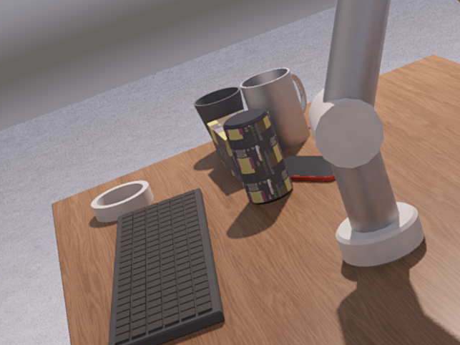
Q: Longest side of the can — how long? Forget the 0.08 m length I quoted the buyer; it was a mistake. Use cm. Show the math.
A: Depth ~ 136.5 cm
Opposite edges: (242, 111), (273, 201)
Size in pixels = sqrt((273 - 242)**2 + (201 - 111)**2) = 95 px
Focal length ~ 990 px
True size = depth * size in pixels / focal length = 136.5 * 95 / 990 = 13.1 cm
